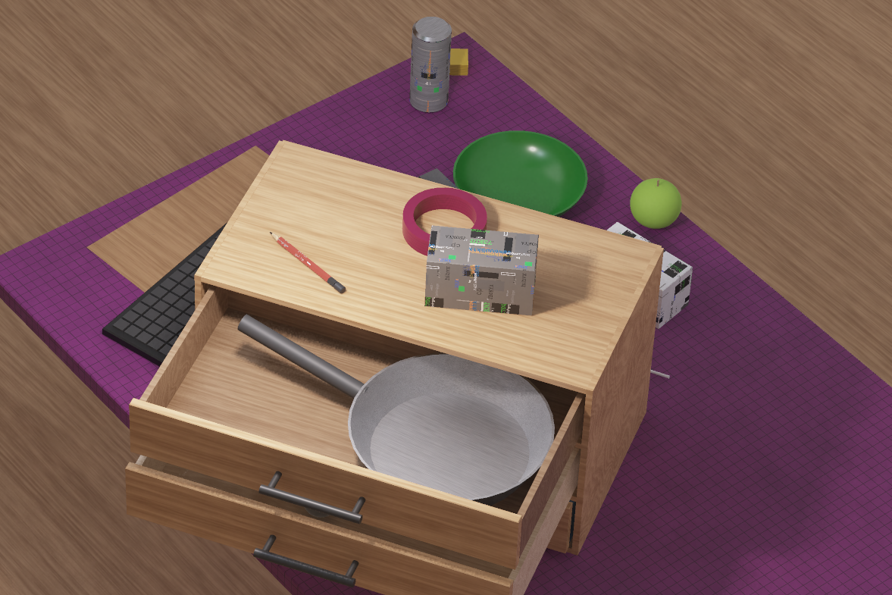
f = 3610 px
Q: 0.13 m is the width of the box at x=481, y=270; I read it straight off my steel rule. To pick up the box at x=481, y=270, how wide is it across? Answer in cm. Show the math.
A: Actual size ~ 13.0 cm (from the question)
So the width is 13.0 cm.
